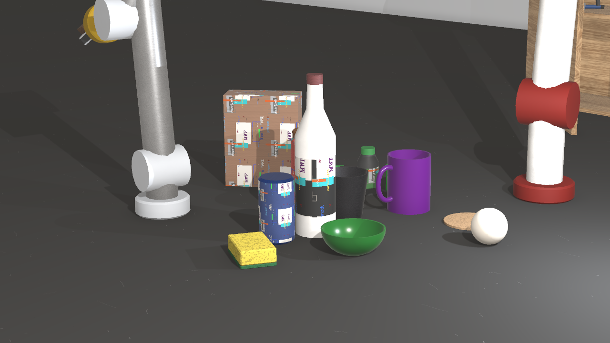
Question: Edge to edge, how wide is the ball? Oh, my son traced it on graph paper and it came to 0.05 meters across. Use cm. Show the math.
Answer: Actual size ≈ 5.0 cm (your figure)
Answer: 5.0 cm
